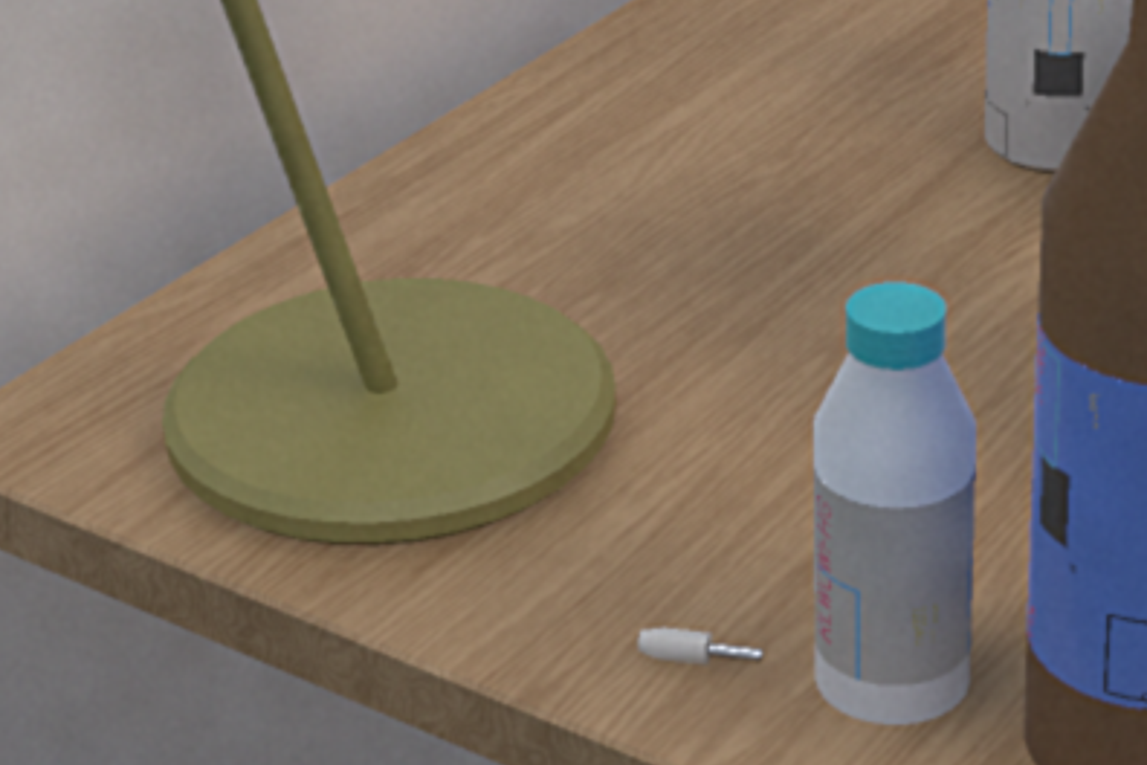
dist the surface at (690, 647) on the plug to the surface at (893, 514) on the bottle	0.1 m.
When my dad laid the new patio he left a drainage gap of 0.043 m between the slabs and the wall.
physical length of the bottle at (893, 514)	0.14 m.
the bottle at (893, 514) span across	0.05 m.
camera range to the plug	0.91 m.
